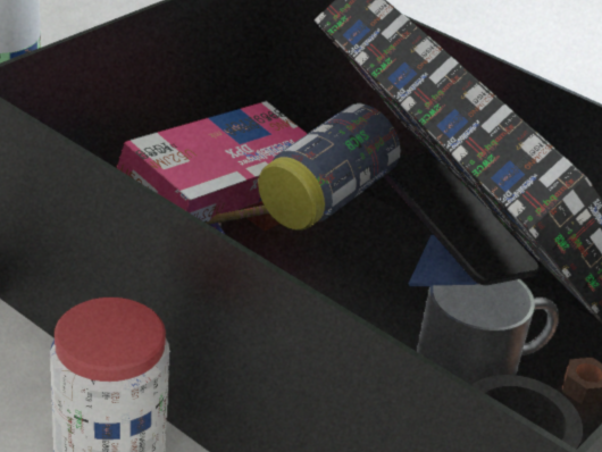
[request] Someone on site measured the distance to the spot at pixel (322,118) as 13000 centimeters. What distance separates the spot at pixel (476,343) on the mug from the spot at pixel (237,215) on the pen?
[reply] around 25.5 centimeters
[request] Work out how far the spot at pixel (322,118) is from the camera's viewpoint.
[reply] Roughly 133.7 centimeters. The 13000 centimeters figure must have the wrong number or unit.
